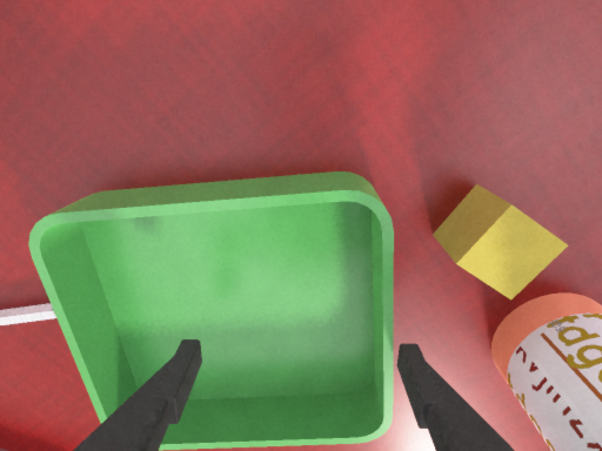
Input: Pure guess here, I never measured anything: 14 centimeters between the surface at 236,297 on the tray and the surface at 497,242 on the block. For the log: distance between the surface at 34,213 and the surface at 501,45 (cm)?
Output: 19.2 centimetres
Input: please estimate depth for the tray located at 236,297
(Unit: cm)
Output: 15.7 centimetres
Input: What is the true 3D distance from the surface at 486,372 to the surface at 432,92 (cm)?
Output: 13.6 centimetres
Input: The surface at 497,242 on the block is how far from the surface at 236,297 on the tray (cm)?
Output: 10.6 centimetres
